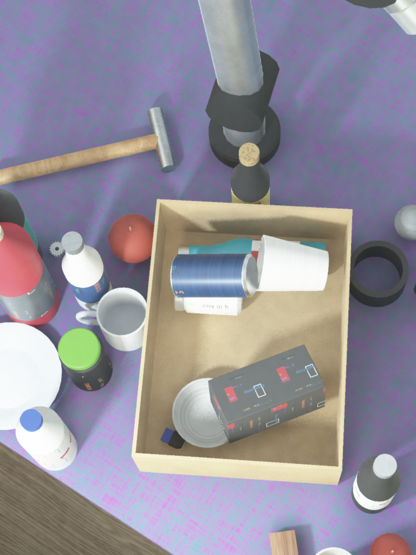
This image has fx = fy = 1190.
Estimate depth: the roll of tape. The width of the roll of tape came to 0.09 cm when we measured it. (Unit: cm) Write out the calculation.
0.09 cm can't be right, so I'll go by the picture.
Real span ≈ 9.0 cm
Edge pixels: (349, 272), (408, 275)
Span in the image = sqrt((408 - 349)^2 + (275 - 272)^2) = 59 px
Depth = focal length * real span / span in the image = 1190 * 9.0 / 59 = 181.5 cm
